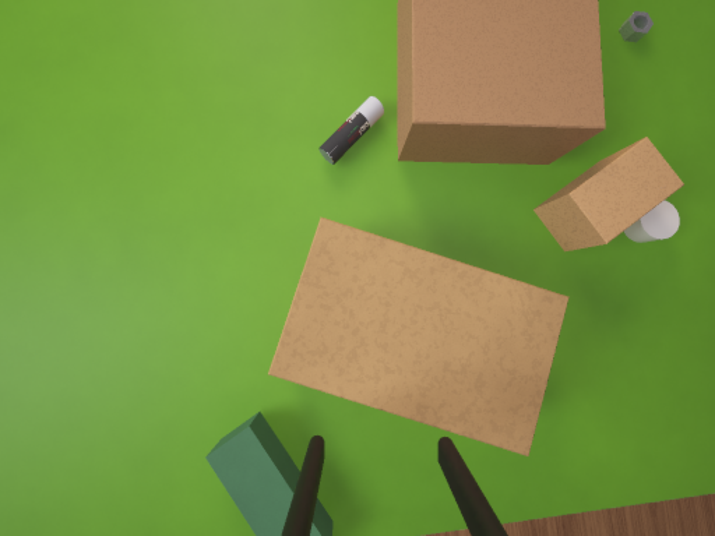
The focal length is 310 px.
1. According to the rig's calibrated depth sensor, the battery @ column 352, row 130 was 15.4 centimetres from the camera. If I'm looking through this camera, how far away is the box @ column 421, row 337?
roughly 11.7 centimetres
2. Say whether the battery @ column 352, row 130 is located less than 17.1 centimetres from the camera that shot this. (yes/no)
yes
